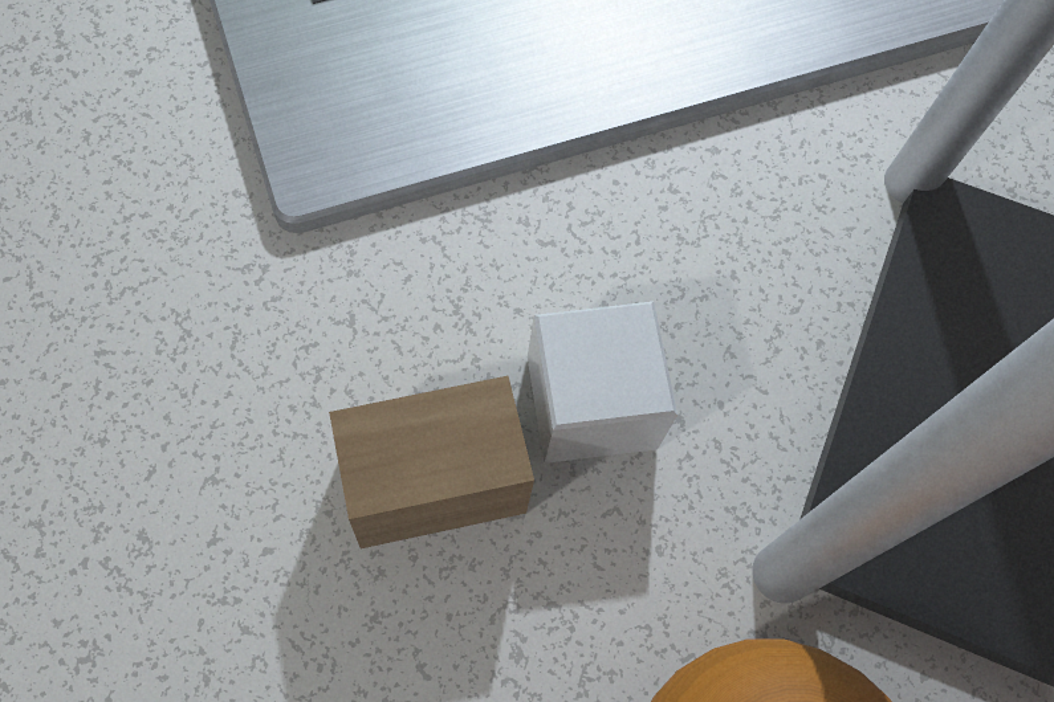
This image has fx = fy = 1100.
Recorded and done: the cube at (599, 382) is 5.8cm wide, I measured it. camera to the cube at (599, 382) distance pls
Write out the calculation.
Physical span: about 5.8 cm (from the question)
Edge pixels: (534, 389), (667, 373)
Span in pixels = sqrt((667 - 534)^2 + (389 - 373)^2) = 134 px
Depth = focal length * physical span / span in pixels = 1100 * 5.8 / 134 = 47.6 cm
